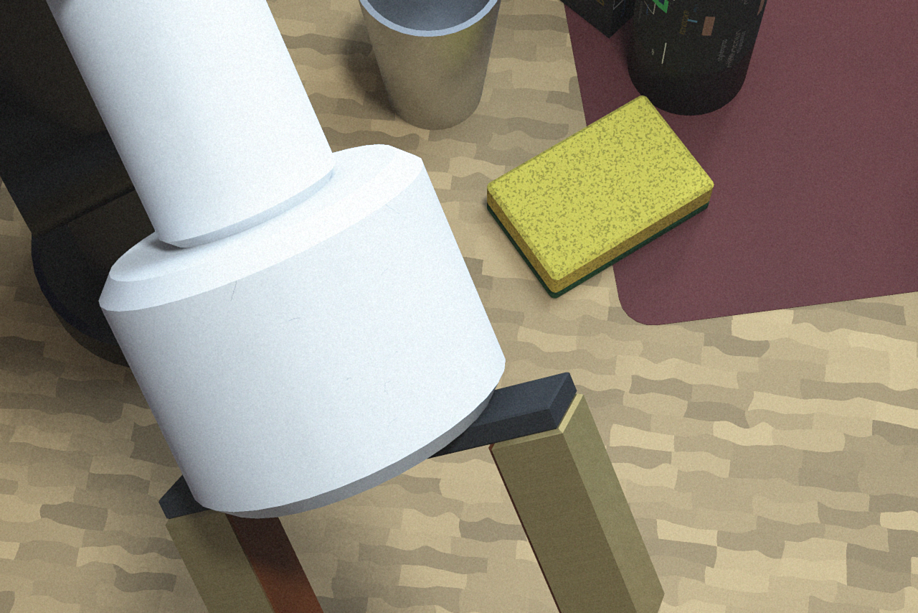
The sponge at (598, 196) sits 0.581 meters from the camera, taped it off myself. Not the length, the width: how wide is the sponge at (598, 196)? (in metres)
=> 0.046
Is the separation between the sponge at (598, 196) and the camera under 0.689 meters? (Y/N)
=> Y
